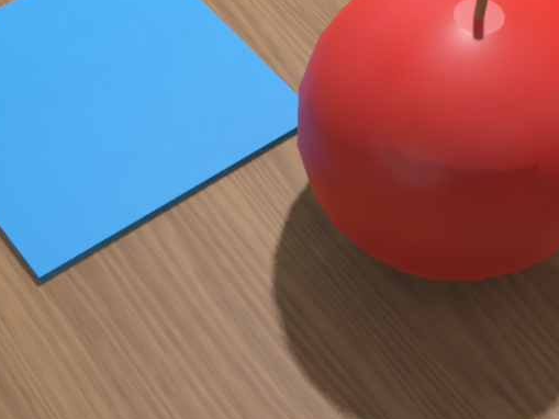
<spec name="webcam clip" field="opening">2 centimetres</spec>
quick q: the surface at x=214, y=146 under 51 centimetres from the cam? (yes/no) yes
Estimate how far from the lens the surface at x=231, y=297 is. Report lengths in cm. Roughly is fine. Estimated at 32 centimetres.
